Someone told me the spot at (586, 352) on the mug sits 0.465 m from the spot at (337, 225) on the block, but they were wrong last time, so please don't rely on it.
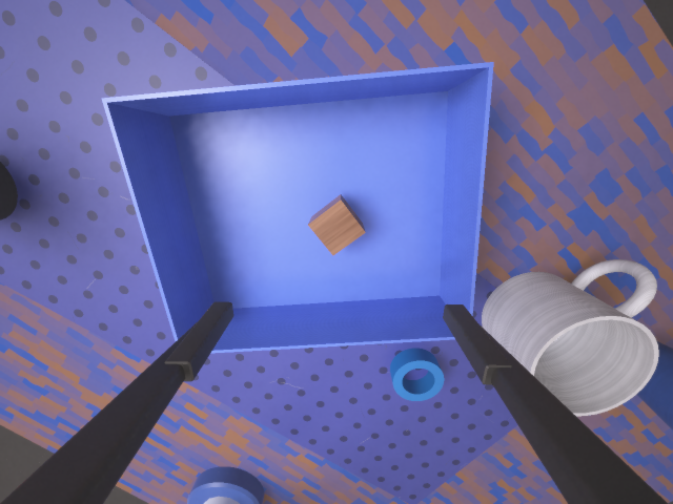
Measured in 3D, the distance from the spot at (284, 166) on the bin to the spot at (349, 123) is 0.062 m.
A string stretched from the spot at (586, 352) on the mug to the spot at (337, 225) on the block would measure 0.249 m.
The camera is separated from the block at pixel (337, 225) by 0.22 m.
